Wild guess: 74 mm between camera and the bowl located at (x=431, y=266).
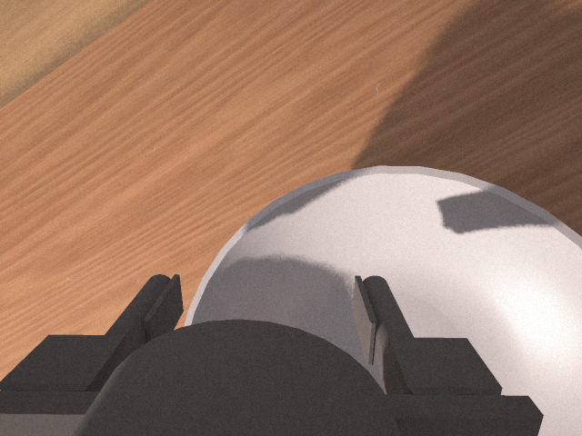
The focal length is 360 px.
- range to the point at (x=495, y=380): 80 mm
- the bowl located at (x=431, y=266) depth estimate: 159 mm
